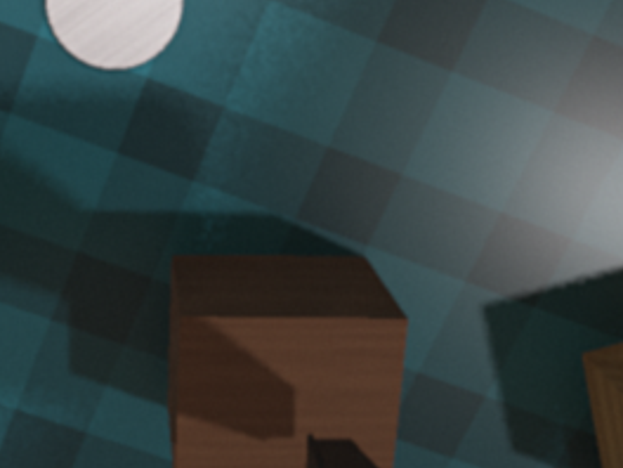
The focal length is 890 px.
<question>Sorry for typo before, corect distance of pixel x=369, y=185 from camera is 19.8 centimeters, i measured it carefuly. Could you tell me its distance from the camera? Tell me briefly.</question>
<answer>The camera is 19.8 centimeters from pixel x=369, y=185.</answer>
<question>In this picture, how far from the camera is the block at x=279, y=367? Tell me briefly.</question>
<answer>17.5 centimeters from the camera.</answer>
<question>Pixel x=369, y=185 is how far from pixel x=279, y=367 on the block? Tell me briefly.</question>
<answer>I get 4.7 centimeters.</answer>
